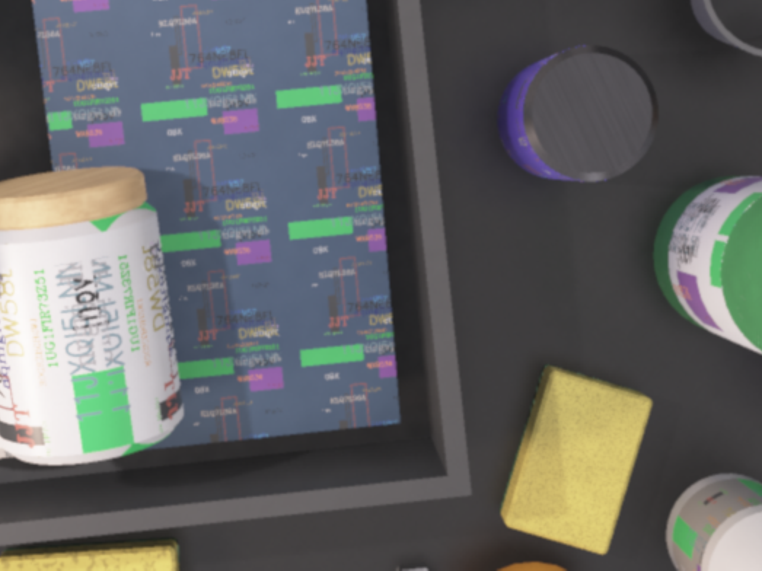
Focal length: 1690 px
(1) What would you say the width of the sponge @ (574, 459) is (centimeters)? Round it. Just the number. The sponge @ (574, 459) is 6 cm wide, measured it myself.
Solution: 6
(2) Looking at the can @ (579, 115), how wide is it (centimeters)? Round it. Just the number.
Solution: 6
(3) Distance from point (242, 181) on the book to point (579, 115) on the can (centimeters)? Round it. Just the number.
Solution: 17
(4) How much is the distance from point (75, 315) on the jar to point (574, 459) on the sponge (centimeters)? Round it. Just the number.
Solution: 30
